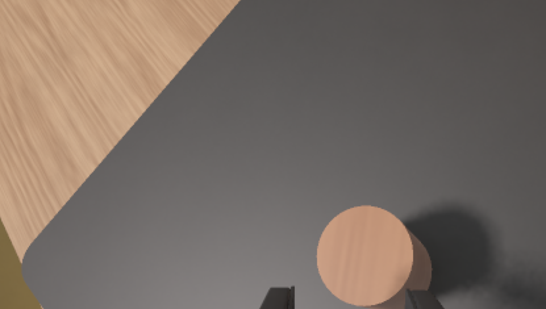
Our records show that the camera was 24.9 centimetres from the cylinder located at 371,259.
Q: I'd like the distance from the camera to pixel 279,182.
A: ~34.7 centimetres.
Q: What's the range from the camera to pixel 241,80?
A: ~38.2 centimetres.
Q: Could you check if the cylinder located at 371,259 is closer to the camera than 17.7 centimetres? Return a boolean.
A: False
